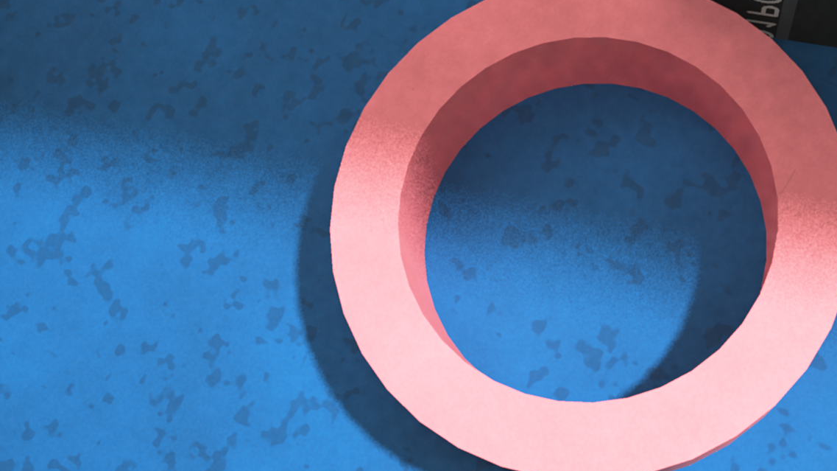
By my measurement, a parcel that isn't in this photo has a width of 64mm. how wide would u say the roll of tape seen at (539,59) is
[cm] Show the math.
Depth ≈ 20.6 cm
Edge pixels: (410, 50), (775, 404)
Size in pixels = √((775 − 410)² + (404 − 50)²) = 508 px
Focal length ≈ 1030 px
Actual size = depth × size in pixels ÷ focal length = 20.6 × 508 ÷ 1030 = 10.2 cm
